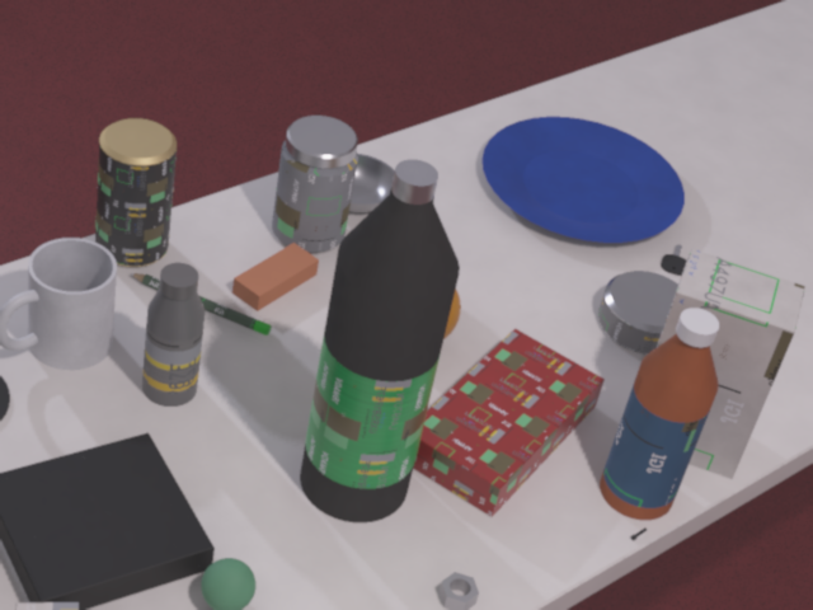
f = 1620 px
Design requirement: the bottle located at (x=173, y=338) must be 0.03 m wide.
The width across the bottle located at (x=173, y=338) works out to 0.04 m.
